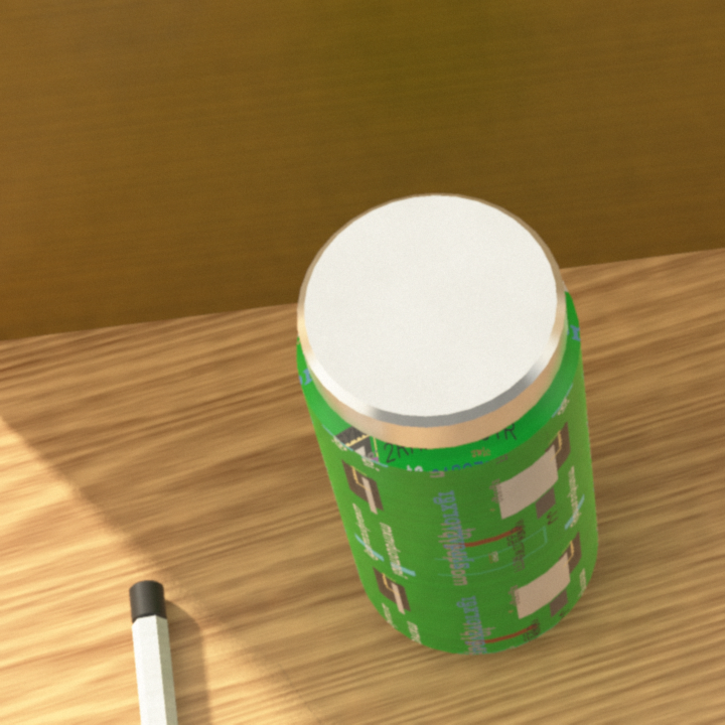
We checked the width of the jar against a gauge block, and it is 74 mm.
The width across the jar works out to 74 mm.
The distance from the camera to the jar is 642 mm.
